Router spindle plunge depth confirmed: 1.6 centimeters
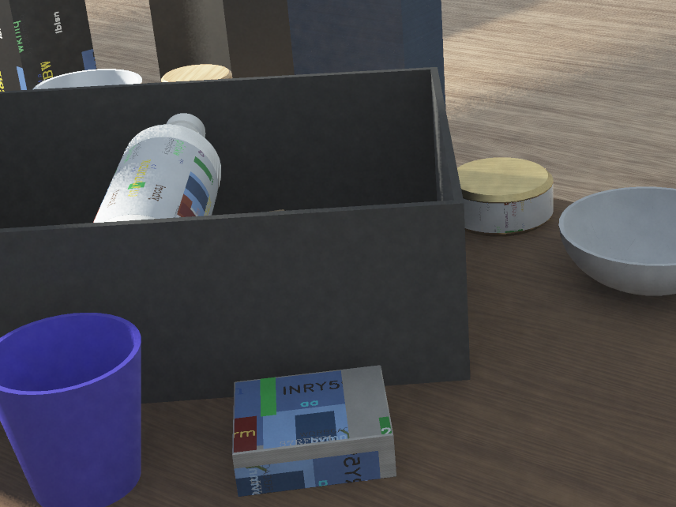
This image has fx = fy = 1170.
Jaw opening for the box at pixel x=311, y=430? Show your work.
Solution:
Distance from the camera ≈ 63.3 cm
Edge pixels: (233, 439), (390, 419)
Size in the image = √((390 - 233)² + (439 - 419)²) = 158 px
True size = distance from the camera · size in the image / focal length = 63.3 · 158 / 1170 = 8.5 cm
